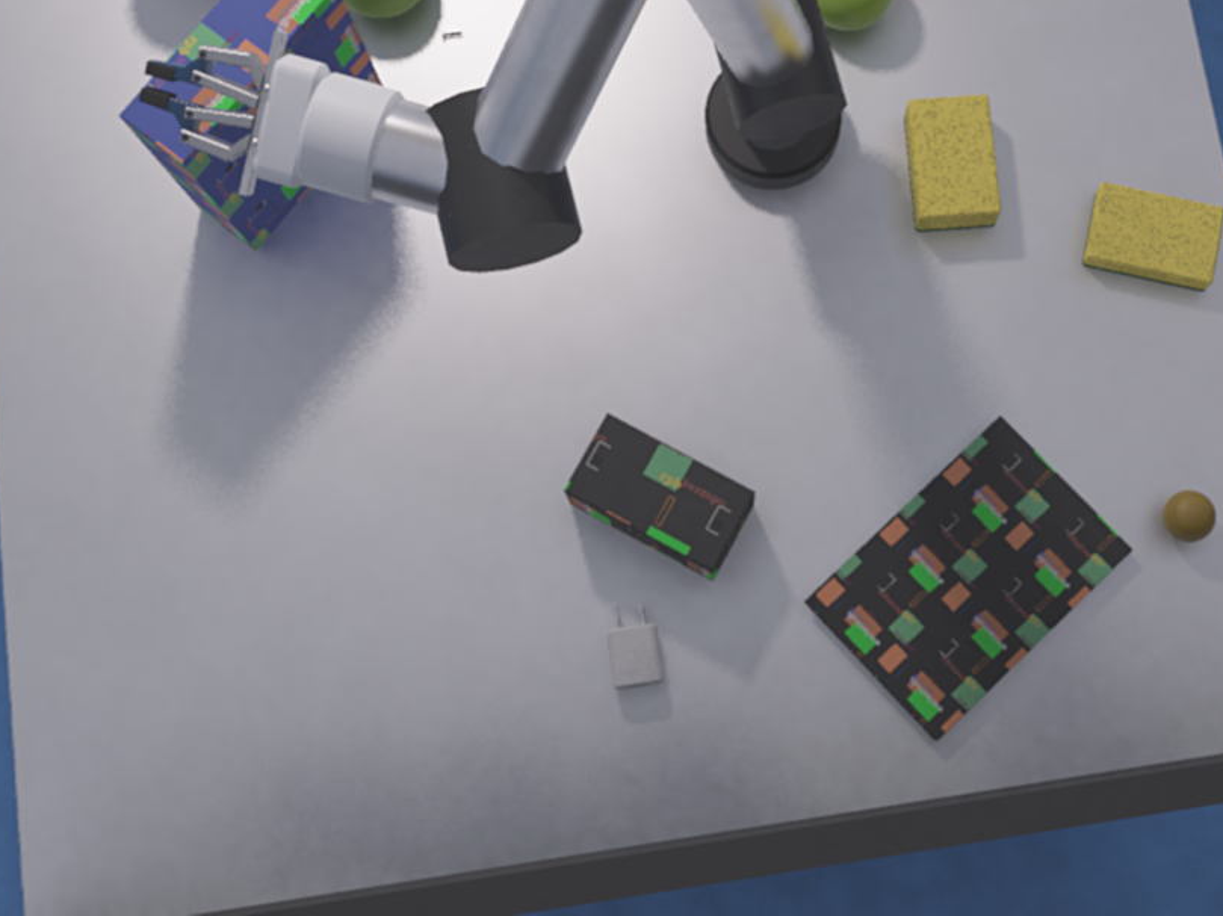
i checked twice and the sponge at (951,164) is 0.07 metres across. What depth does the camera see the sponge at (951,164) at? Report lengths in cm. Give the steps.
True size ~ 7.0 cm (from the question)
Endpoints: (908, 167), (996, 158)
Apparent size = sqrt((996 - 908)**2 + (167 - 158)**2) = 88 px
Focal length ~ 1960 px
Distance from the camera = focal length * true size / apparent size = 1960 * 7.0 / 88 = 155.9 cm
